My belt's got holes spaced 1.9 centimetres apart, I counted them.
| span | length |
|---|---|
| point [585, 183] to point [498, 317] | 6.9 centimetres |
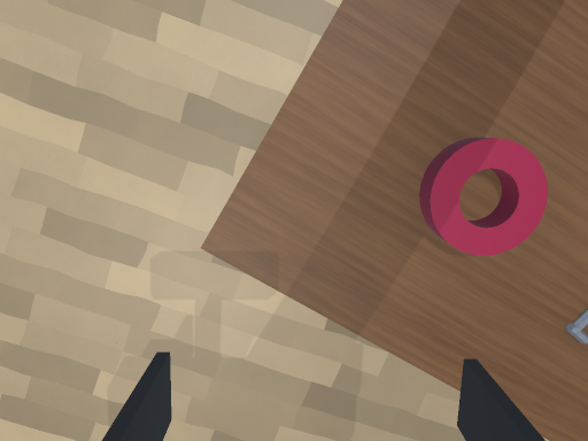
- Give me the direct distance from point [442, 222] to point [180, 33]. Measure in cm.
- 12.8 centimetres
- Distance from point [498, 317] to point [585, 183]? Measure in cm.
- 6.9 centimetres
